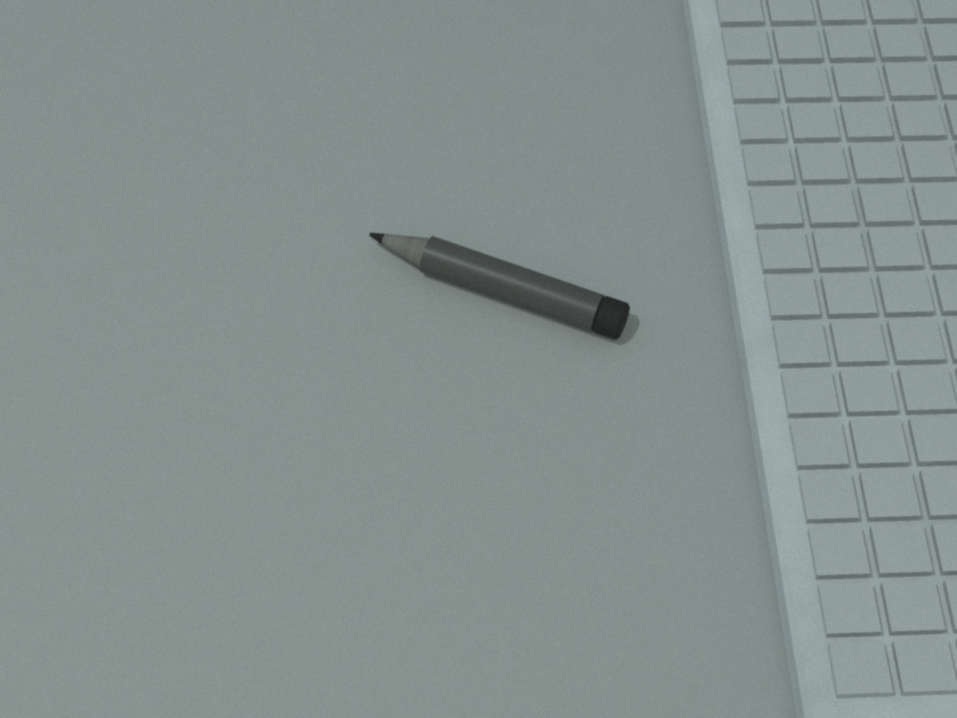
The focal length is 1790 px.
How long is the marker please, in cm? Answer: 9.4 cm
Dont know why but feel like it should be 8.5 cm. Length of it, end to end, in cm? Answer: 9.4 cm
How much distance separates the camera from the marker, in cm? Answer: 59.6 cm
